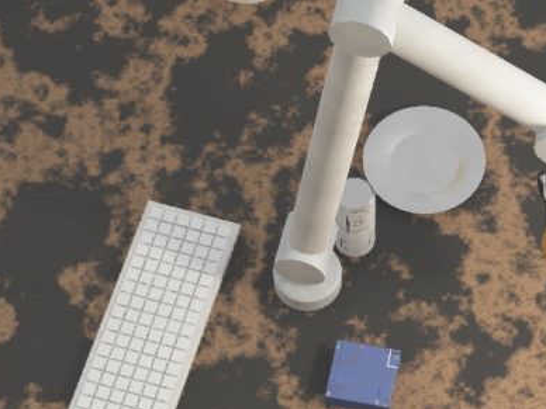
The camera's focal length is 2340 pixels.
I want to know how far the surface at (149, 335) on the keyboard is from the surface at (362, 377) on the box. 0.28 metres
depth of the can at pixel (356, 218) 3 metres
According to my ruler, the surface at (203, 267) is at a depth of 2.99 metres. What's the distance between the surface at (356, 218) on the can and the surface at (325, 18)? 0.38 metres
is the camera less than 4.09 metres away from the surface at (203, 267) yep
